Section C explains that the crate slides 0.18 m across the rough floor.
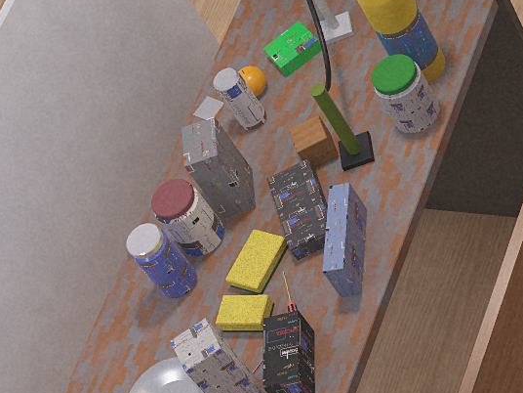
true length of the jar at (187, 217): 0.15 m
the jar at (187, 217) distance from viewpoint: 3.13 m
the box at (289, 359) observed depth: 2.92 m
